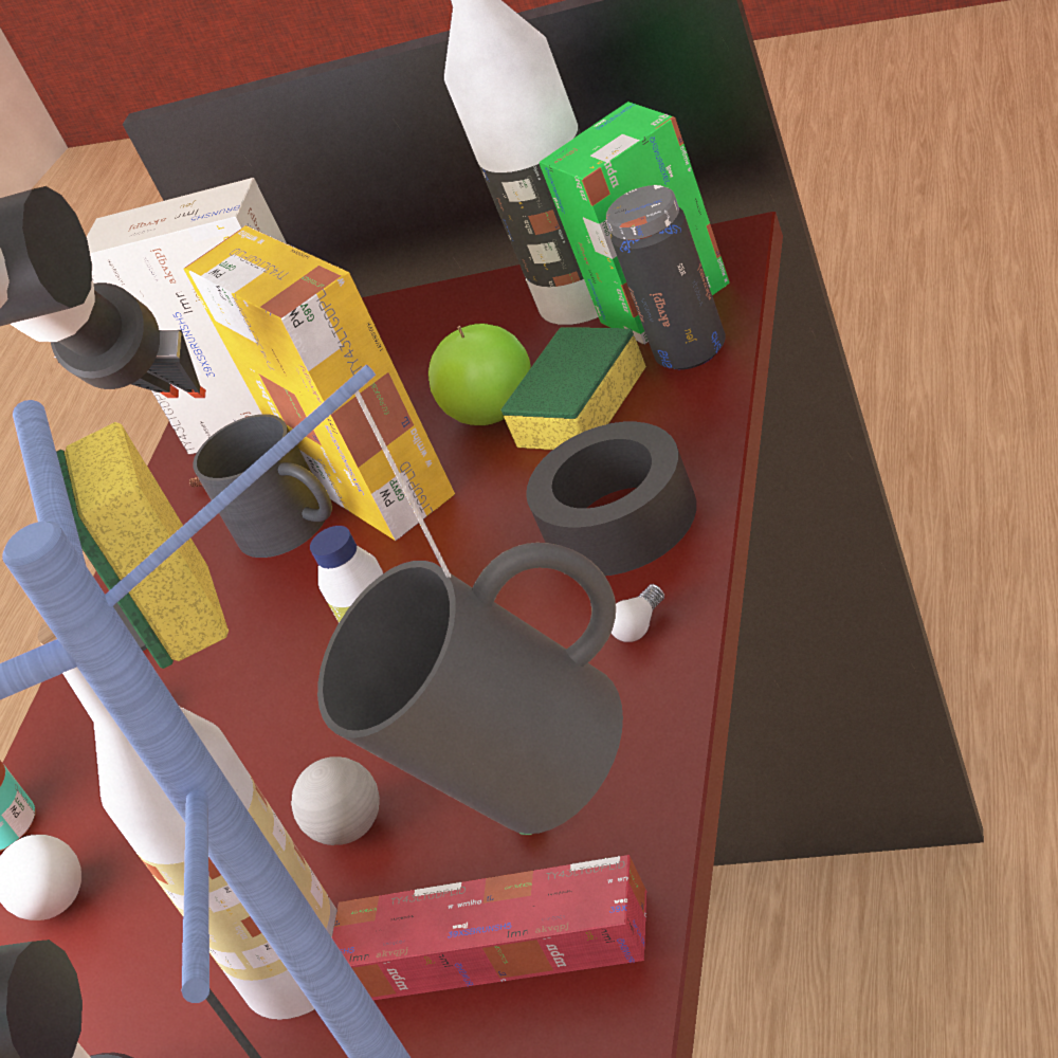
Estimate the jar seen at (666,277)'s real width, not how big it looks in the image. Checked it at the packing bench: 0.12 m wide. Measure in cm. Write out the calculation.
Actual size = 12.0 cm (given)
So the width is 12.0 cm.
